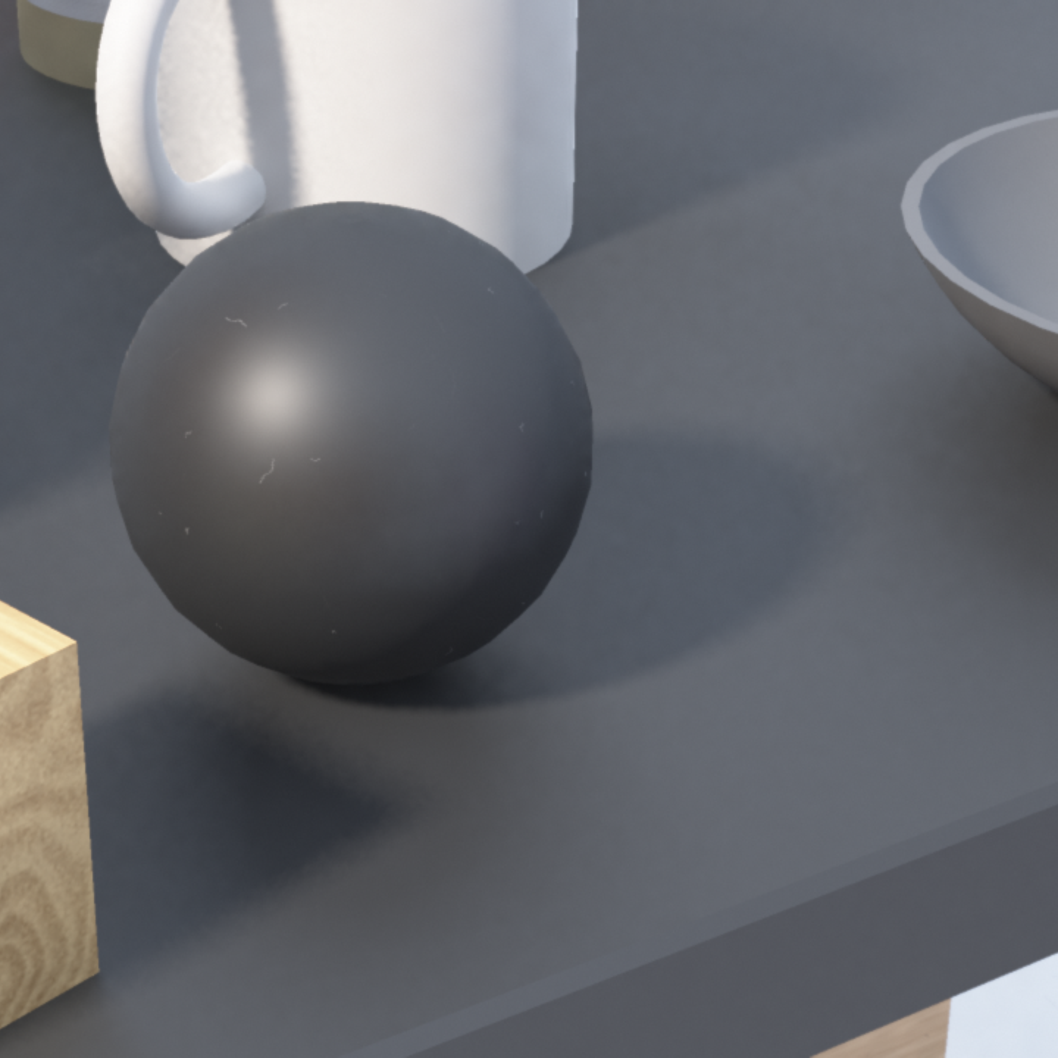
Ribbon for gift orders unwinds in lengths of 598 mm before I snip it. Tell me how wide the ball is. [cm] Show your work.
Distance: about 39.9 cm
Edges: (110, 443), (591, 443)
Span in the image = 591 - 110 = 481 px
Focal length: about 2960 px
True span = distance * span in the image / focal length = 39.9 * 481 / 2960 = 6.5 cm
